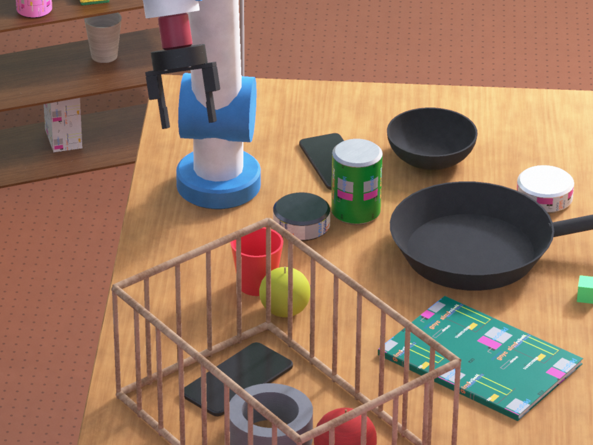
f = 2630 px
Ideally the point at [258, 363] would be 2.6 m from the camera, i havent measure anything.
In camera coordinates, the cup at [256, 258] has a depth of 3.72 m.
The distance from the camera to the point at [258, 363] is 3.63 m.
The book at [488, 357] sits 3.64 m from the camera.
